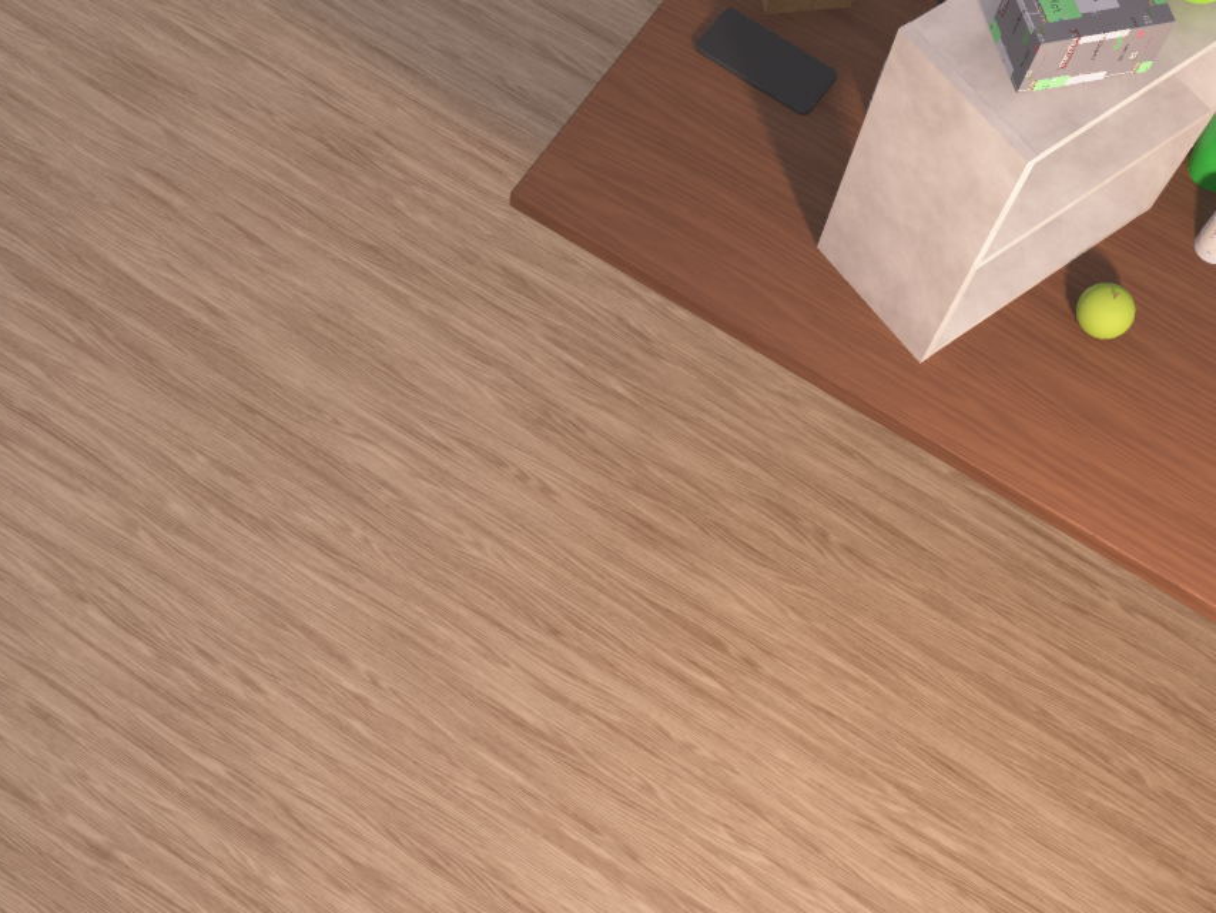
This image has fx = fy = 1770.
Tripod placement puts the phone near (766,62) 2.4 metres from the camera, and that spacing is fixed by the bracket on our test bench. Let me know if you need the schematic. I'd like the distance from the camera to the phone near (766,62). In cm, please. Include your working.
Depth = 240.0 cm, as given
There's nothing to calculate: the depth is 240.0 cm.
